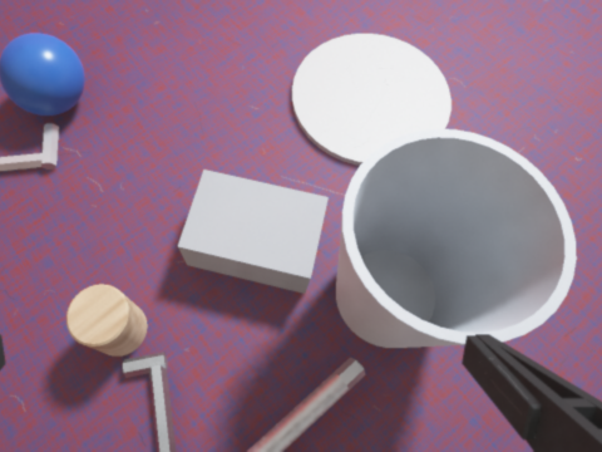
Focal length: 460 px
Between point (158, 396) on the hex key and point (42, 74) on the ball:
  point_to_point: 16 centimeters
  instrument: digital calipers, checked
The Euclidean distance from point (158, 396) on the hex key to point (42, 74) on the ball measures 16 centimeters.
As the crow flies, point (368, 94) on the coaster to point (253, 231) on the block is 11 centimeters.
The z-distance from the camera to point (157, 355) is 20 centimeters.
